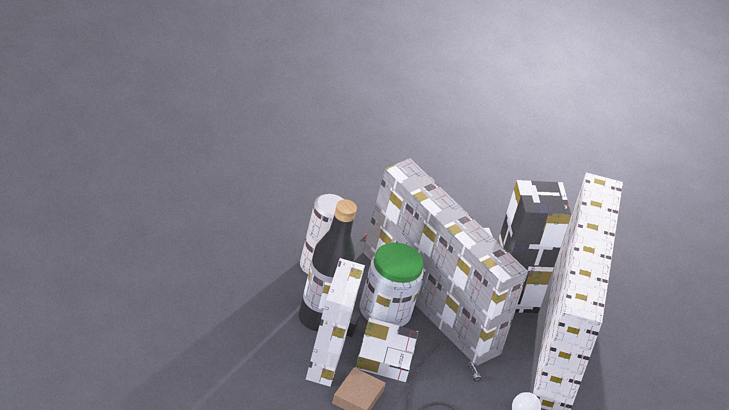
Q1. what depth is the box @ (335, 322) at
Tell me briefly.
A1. The range from the camera to the box @ (335, 322) is 387 cm.

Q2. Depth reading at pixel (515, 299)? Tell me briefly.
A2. The camera is separated from pixel (515, 299) by 398 cm.

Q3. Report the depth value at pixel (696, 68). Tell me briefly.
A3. Pixel (696, 68) has a depth from the camera of 468 cm.

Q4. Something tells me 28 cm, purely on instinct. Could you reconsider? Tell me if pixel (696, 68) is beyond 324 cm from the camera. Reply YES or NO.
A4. YES.

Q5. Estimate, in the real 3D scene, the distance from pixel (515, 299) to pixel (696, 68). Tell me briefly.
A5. Taking depth into account, pixel (515, 299) and pixel (696, 68) are 87 cm apart.

